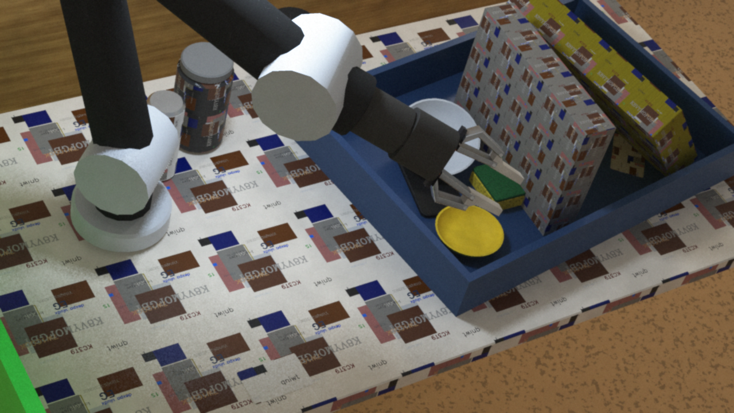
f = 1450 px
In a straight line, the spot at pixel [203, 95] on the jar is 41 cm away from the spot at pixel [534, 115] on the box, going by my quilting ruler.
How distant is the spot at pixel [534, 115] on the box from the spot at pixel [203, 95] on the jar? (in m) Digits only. 0.41
